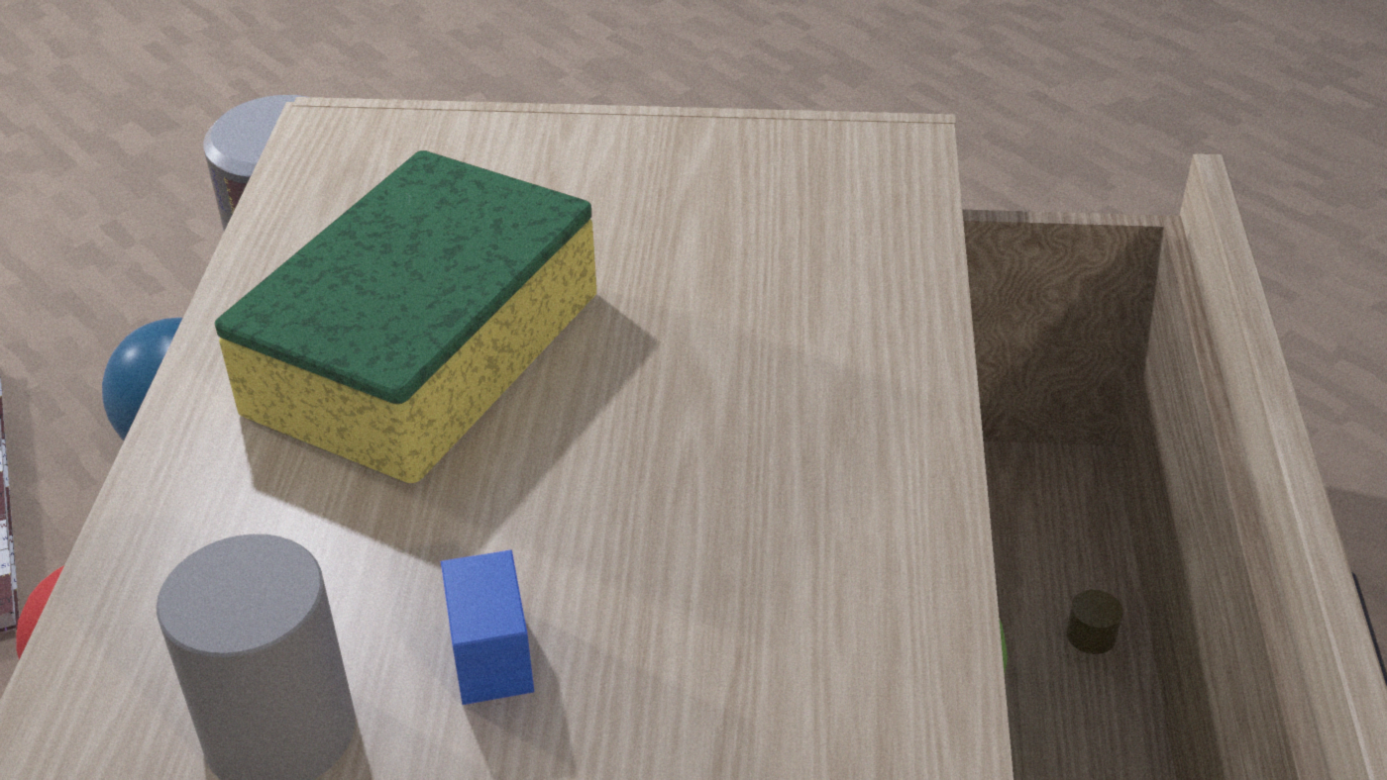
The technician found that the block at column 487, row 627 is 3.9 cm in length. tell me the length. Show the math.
Physical size = 3.9 cm (your figure)
Answer: 3.9 cm
